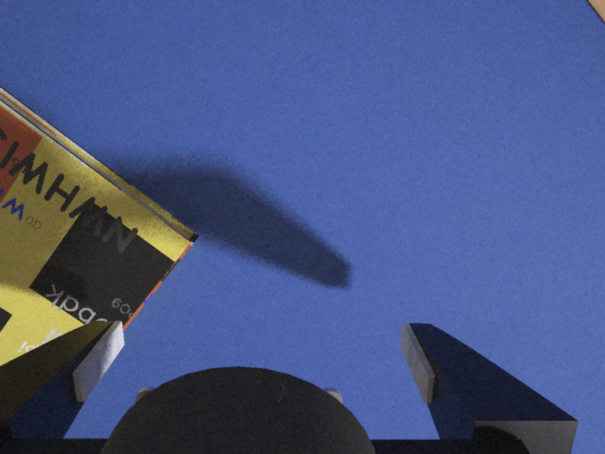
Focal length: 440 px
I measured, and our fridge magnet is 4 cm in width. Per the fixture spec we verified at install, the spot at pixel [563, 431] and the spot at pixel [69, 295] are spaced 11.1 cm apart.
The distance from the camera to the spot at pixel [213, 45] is 10.1 cm.
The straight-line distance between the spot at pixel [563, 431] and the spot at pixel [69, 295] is 11.1 cm.
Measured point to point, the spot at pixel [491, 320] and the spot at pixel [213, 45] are 10.1 cm apart.
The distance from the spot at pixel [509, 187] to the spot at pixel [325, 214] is 4.6 cm.
